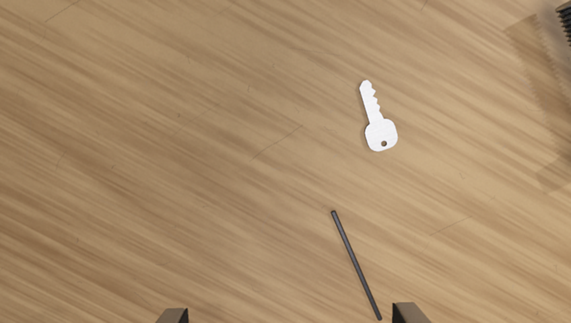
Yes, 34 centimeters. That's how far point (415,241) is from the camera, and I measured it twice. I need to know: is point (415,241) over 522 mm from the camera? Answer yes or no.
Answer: no
